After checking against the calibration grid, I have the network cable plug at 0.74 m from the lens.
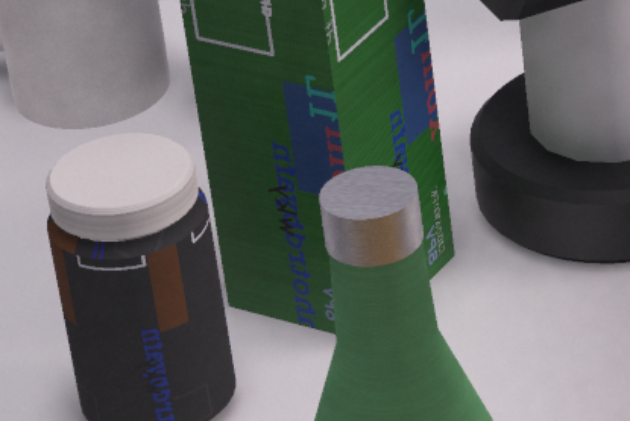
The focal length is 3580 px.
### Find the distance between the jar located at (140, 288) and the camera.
1.34 m.

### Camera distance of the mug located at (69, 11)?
1.56 m.

